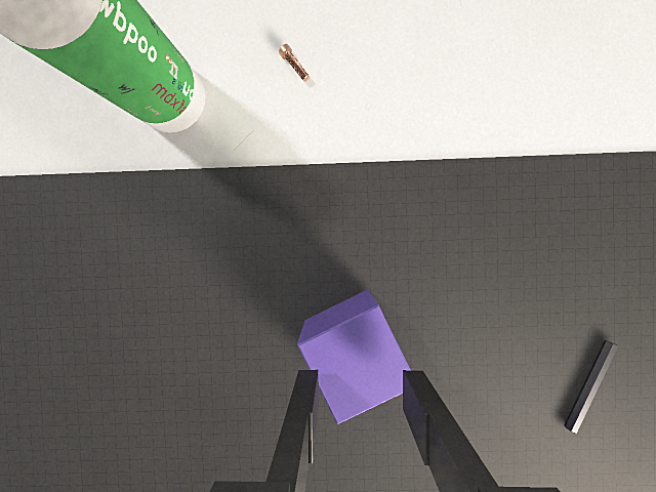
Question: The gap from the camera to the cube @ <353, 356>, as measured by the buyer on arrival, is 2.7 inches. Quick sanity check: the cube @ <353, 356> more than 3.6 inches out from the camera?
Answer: No

